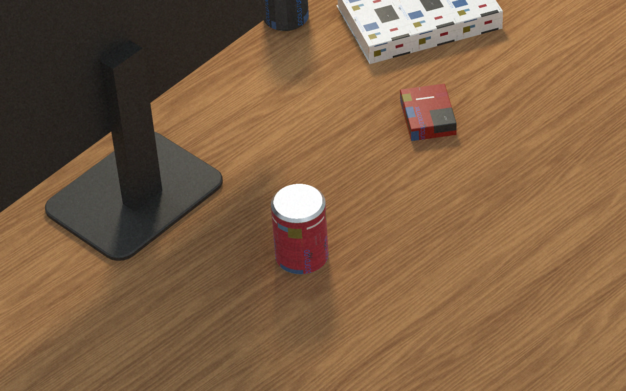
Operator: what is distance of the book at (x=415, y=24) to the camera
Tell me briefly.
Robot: Roughly 3.11 m from the viewpoint.
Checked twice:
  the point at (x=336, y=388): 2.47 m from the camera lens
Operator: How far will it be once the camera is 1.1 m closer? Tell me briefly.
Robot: That would be 1.37 m.
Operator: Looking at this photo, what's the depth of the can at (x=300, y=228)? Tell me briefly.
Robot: It's 2.54 m away.
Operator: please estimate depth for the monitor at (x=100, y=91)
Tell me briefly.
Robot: 2.55 m.
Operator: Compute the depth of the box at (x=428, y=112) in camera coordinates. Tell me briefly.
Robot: 2.78 m from the camera.
